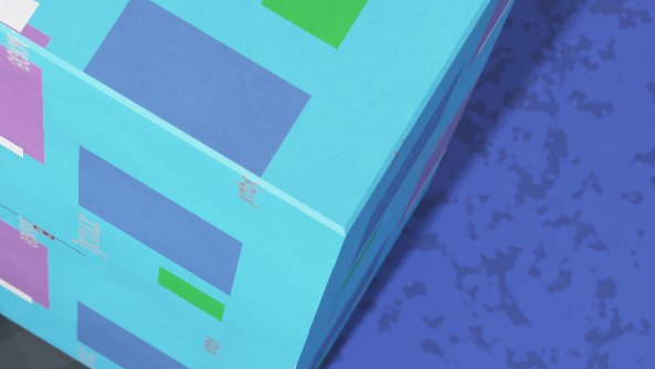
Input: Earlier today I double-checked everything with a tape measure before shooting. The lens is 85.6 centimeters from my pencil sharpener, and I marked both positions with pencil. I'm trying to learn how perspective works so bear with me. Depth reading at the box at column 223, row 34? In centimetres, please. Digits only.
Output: 41.1
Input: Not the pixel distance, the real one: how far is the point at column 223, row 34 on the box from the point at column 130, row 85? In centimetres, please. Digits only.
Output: 1.5
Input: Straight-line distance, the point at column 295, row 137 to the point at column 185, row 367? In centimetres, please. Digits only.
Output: 14.7
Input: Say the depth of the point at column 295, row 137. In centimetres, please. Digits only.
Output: 40.8
